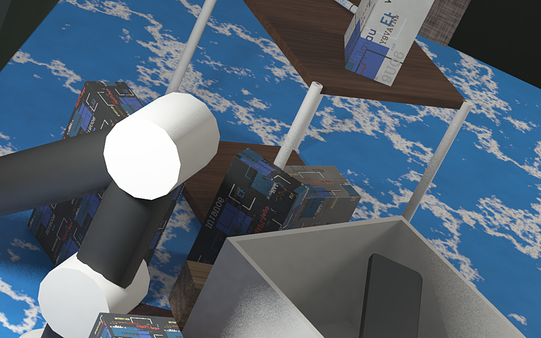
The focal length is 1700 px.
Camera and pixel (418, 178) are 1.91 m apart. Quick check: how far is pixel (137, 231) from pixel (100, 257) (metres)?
0.04
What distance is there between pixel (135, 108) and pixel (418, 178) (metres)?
0.55
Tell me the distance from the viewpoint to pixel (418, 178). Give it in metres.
1.91
